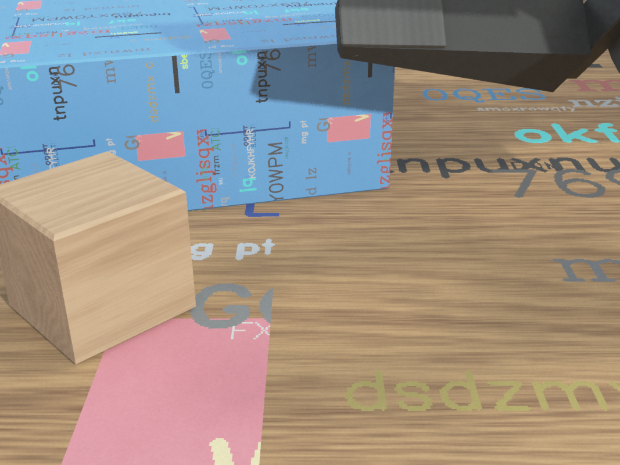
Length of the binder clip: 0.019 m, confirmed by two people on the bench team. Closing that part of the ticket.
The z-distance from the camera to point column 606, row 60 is 0.462 m.
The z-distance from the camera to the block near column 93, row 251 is 0.202 m.
